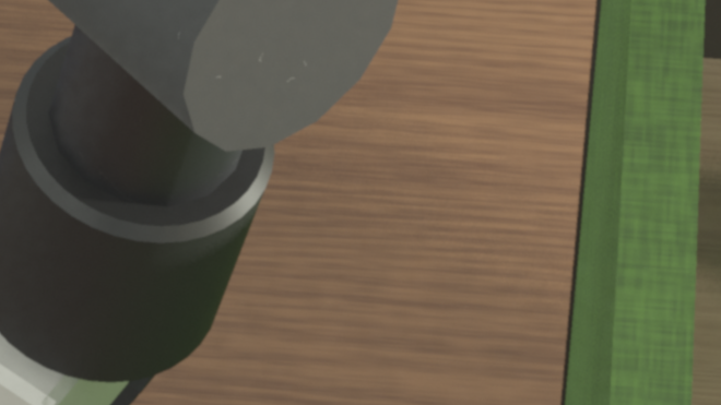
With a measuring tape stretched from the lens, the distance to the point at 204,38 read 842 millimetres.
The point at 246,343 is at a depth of 2495 millimetres.
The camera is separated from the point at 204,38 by 842 millimetres.
